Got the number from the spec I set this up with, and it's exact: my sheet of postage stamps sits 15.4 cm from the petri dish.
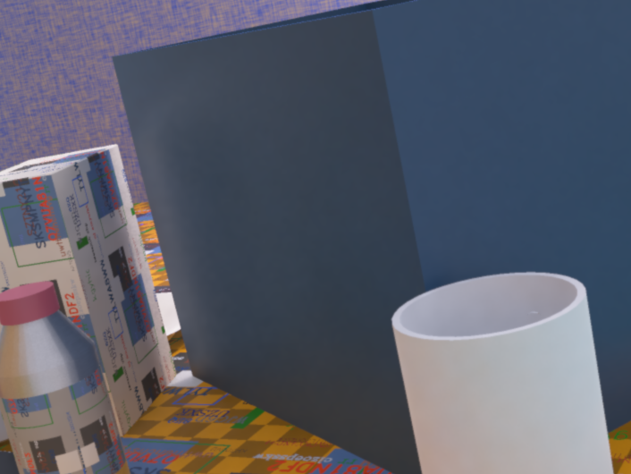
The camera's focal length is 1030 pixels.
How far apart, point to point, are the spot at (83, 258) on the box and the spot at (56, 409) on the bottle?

Roughly 12.2 cm in a straight line.

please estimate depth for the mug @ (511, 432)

Somewhere near 36.4 cm.

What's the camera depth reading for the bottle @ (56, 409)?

51.6 cm.

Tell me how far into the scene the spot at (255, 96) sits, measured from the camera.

Approximately 51.1 cm.

